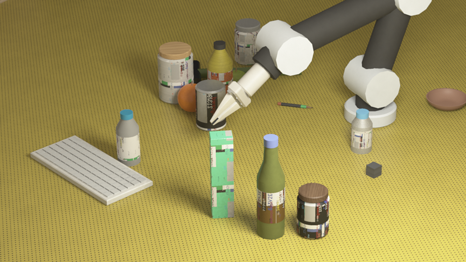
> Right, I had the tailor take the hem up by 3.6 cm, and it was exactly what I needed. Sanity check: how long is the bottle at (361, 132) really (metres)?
It's 0.11 metres long.
